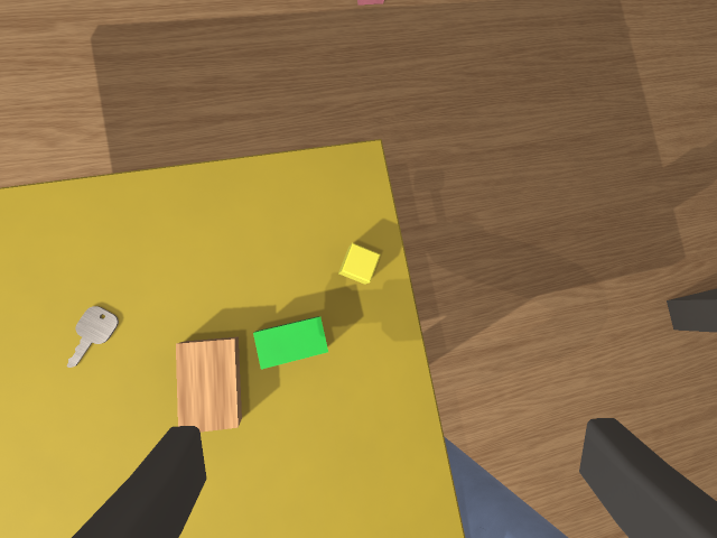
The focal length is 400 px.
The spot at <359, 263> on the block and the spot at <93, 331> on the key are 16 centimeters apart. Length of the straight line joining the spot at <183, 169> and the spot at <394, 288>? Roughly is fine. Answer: I get 16 centimeters.
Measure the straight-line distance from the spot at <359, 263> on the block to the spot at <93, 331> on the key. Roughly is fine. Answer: Based on your figure, 16 centimeters.
